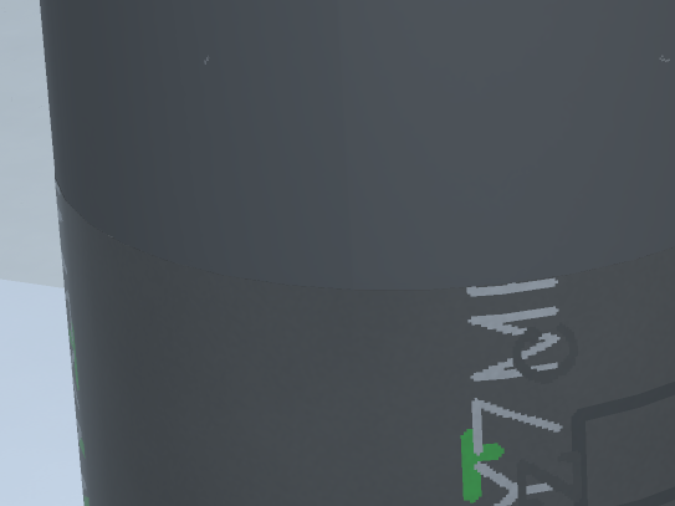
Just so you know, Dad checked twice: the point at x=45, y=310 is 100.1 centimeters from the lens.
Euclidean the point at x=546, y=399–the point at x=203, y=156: 6.1 centimeters.
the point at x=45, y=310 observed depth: 100.1 centimeters.
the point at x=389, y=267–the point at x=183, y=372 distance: 4 centimeters.
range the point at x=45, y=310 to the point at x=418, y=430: 52.1 centimeters.
